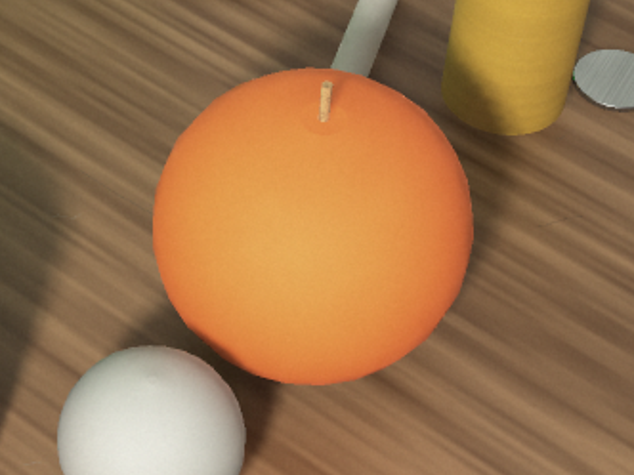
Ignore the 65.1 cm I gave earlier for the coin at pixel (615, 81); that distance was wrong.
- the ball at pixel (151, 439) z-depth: 39.7 cm.
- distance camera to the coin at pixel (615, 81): 54.4 cm.
